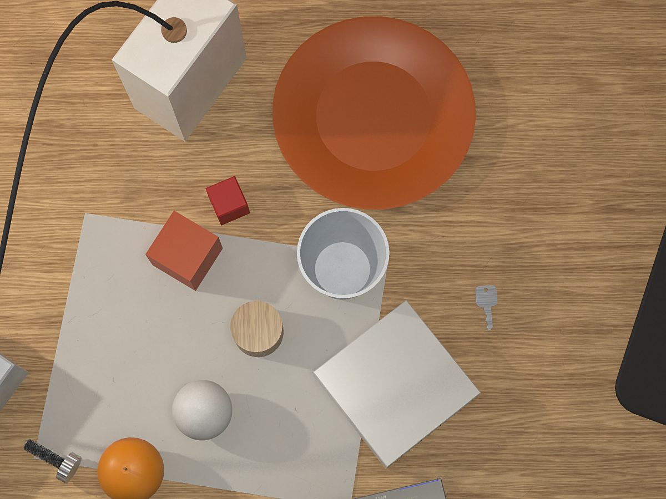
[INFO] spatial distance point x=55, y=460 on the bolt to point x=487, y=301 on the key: 17.4 in
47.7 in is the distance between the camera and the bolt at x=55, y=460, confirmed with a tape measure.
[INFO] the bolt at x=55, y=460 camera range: 47.7 in
